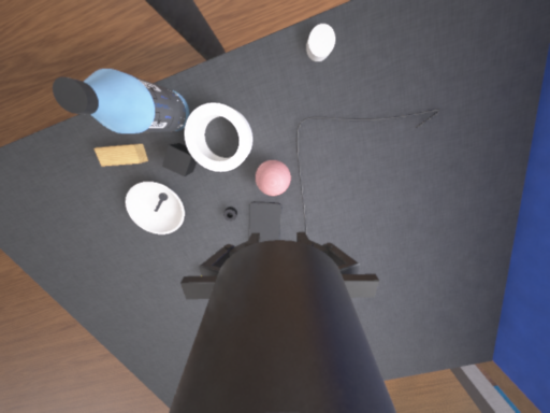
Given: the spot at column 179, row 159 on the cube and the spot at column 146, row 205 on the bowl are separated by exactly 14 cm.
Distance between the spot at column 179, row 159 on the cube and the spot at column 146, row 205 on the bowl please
14 cm
